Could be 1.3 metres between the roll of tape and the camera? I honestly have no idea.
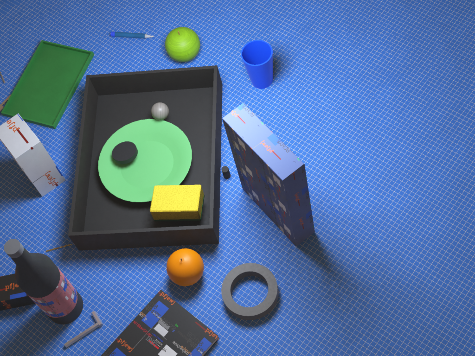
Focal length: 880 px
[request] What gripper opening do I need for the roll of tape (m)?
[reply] 0.11
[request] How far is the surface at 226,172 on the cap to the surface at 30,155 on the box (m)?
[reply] 0.41
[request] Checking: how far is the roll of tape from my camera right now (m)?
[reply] 1.76
